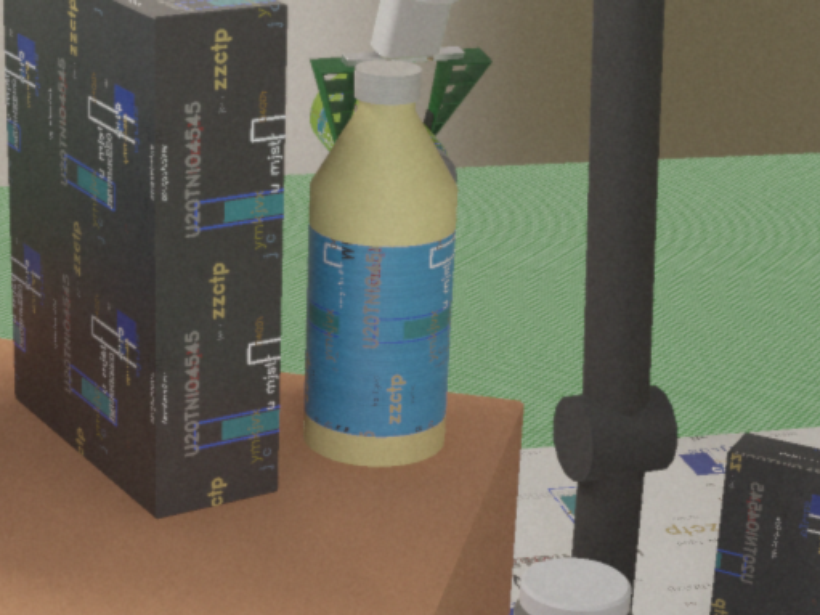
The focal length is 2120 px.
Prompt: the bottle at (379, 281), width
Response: About 66 mm

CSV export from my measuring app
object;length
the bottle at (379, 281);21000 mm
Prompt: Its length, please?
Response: I think there's been a mix-up: it looks like 186 mm, not 21000 mm.

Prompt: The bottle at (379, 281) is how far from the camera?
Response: About 958 mm

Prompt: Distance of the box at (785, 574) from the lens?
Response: About 1311 mm

